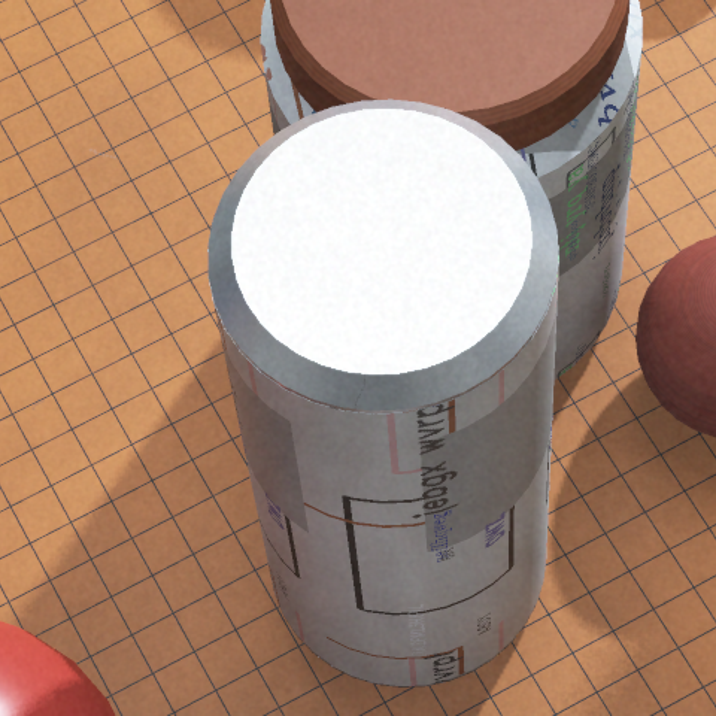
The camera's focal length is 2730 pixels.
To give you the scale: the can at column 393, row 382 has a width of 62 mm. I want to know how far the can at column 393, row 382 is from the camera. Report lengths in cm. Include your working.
Real size ≈ 6.2 cm (from the question)
Endpoints: (233, 393), (552, 393)
Size in pixels = 552 − 233 = 319 px
Distance from the camera = focal length × real size / size in pixels = 2730 × 6.2 / 319 = 53.1 cm
